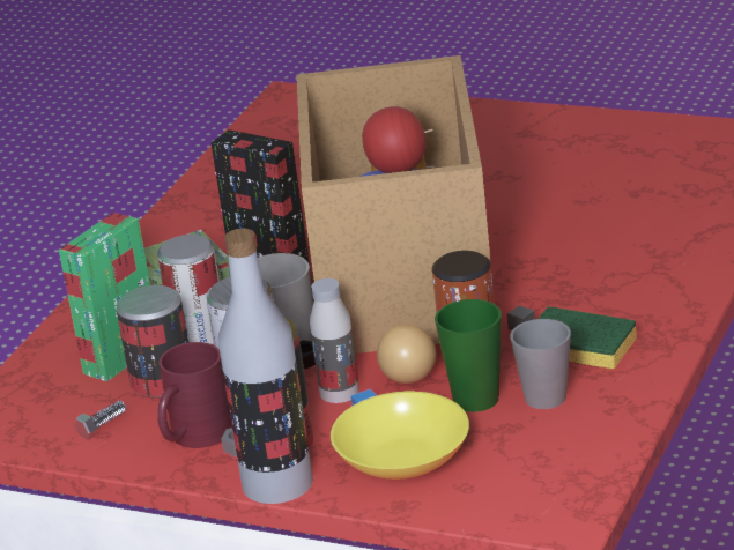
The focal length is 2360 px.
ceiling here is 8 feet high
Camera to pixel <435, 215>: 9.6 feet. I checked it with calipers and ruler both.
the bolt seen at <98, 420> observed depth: 9.6 feet
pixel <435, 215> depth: 9.6 feet
